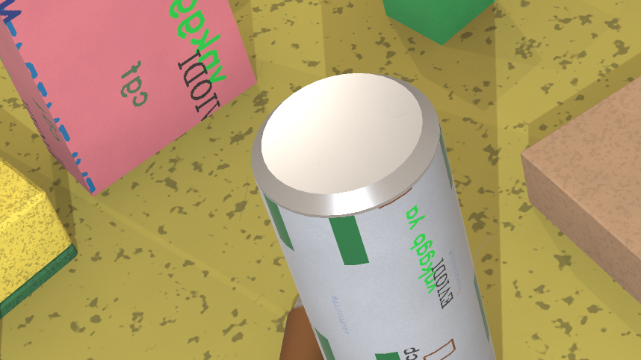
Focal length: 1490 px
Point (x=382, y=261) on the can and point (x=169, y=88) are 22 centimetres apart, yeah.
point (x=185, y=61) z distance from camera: 61 centimetres
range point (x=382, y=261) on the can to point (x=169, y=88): 22 centimetres
